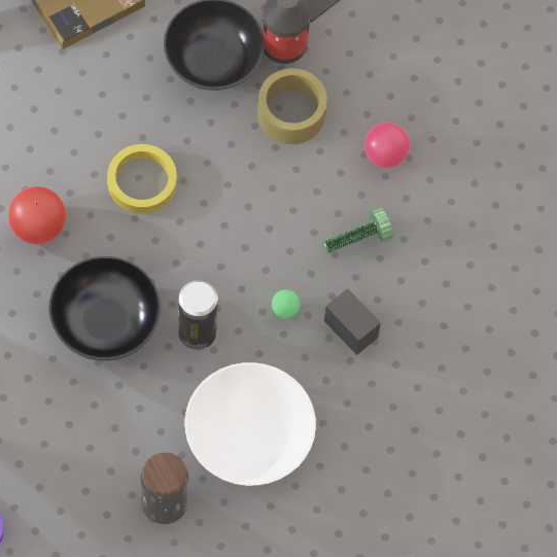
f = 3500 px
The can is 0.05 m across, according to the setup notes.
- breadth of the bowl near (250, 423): 0.17 m
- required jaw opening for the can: 0.05 m
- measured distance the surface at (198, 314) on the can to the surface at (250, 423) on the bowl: 0.18 m
